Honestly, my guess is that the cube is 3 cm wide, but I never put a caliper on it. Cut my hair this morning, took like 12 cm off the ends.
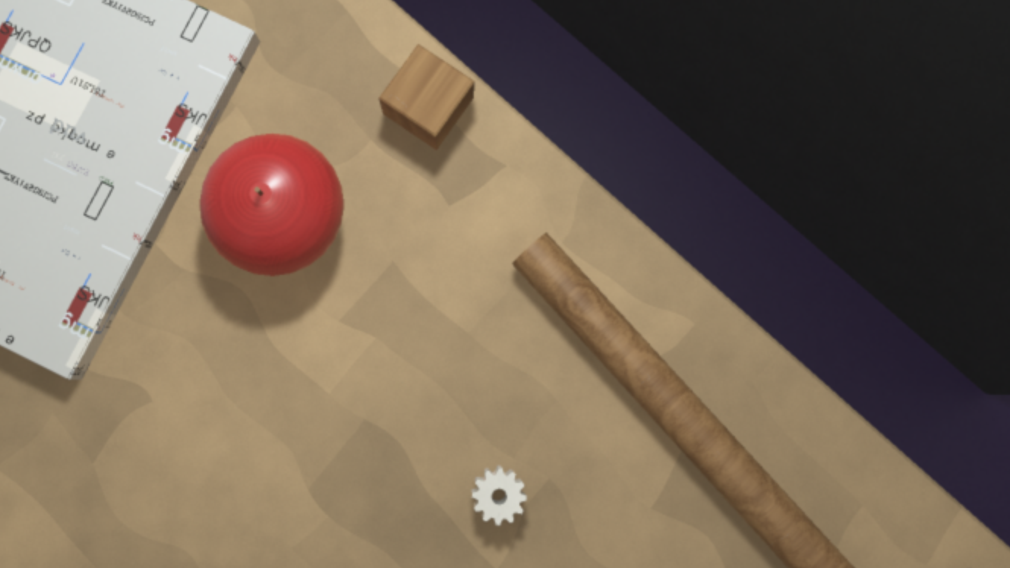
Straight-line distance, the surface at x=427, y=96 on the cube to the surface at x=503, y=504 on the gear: 21 cm.
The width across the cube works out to 3.9 cm.
